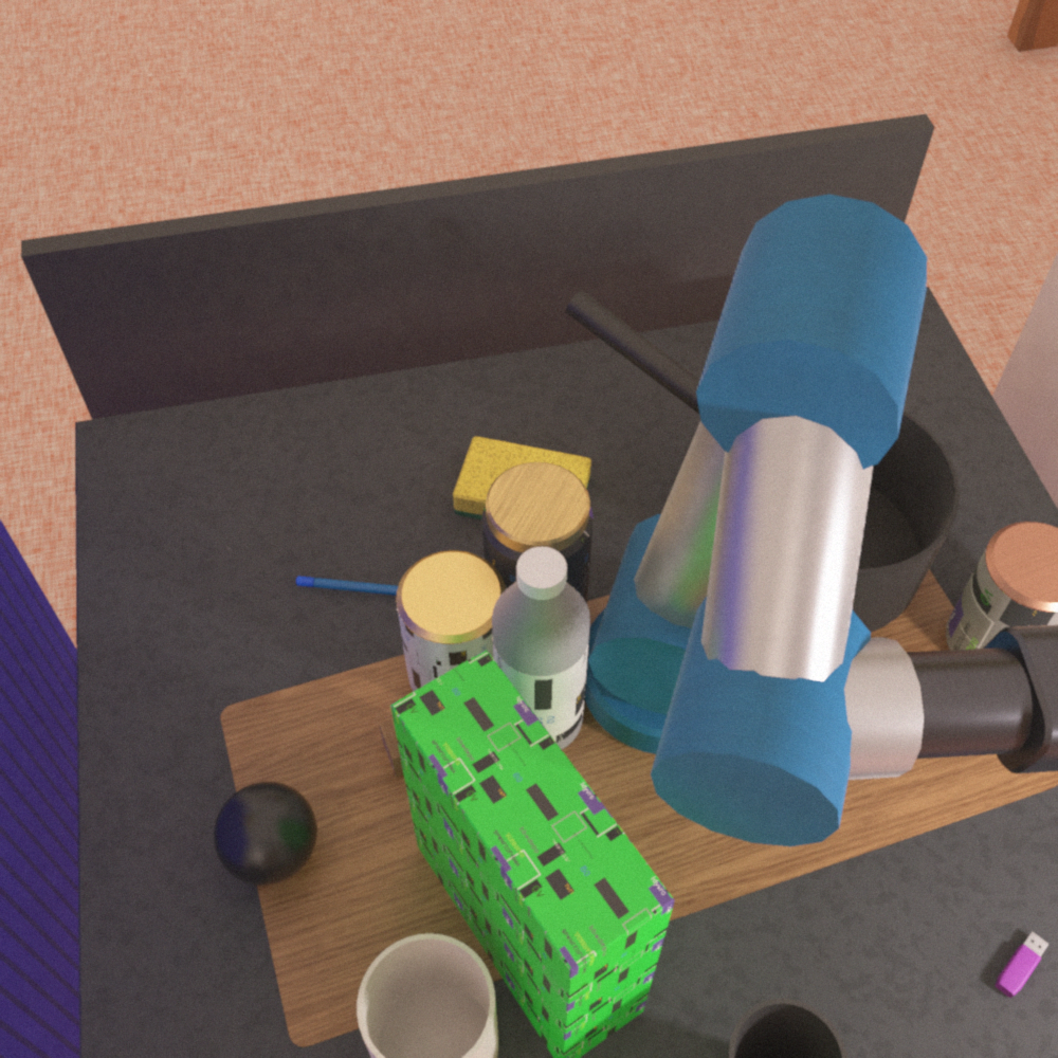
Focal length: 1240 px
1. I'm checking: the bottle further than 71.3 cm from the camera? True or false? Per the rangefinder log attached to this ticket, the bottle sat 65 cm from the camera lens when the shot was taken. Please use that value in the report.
false
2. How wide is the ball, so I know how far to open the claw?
roughly 5.5 cm
